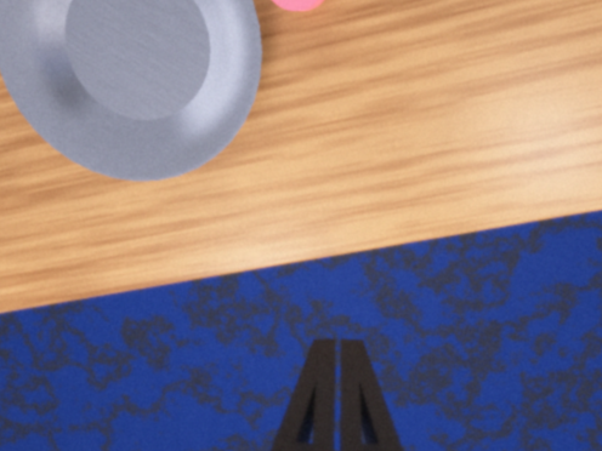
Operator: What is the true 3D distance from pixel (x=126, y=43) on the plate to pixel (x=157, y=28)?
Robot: approximately 2.2 centimetres
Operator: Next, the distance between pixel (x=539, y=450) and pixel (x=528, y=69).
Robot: approximately 109.1 centimetres
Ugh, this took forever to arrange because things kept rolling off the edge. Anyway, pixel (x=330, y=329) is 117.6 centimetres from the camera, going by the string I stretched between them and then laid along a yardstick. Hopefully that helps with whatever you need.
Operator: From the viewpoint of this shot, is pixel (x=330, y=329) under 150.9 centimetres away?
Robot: yes
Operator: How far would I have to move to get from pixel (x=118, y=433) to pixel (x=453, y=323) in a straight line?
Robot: approximately 79.4 centimetres
